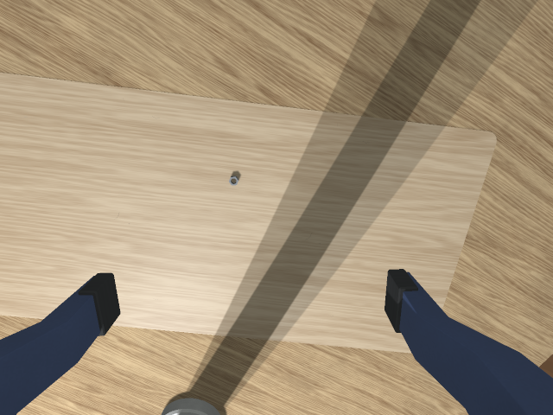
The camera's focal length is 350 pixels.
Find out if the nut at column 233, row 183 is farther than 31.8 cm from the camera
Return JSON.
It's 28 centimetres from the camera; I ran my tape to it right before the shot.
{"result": false}
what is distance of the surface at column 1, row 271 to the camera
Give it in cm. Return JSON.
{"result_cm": 30.9}
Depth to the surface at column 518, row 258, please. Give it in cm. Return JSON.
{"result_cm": 30.7}
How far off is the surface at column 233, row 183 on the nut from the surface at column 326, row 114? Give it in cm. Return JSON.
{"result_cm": 9}
